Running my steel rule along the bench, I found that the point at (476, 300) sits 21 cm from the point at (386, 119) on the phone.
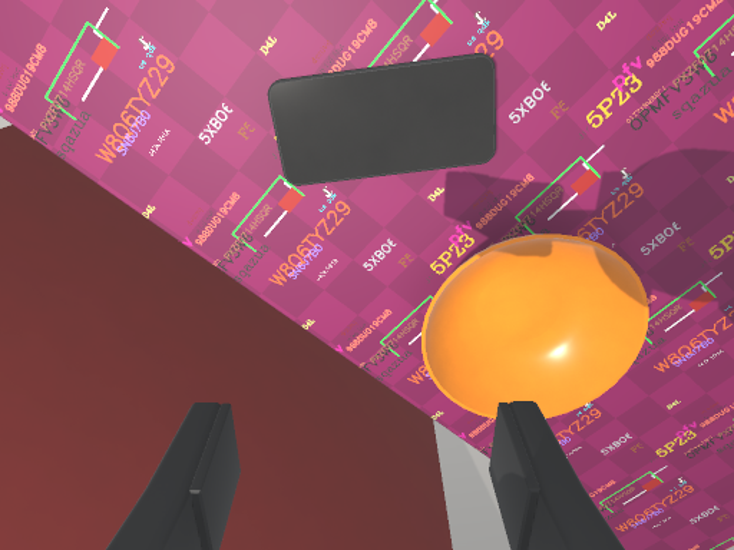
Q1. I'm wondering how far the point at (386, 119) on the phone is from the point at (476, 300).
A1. 21 cm.

